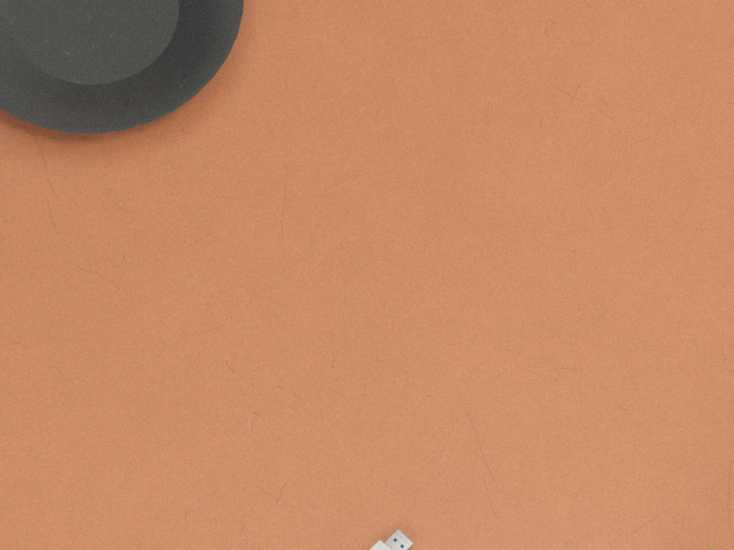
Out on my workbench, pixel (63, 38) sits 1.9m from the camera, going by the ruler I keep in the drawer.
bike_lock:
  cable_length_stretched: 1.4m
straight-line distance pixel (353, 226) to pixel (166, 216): 0.1m
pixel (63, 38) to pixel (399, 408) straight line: 0.3m
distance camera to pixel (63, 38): 1.9m
